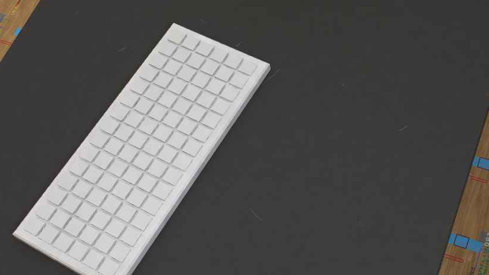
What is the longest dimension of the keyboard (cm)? 30cm
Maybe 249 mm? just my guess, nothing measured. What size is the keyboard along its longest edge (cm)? 30cm
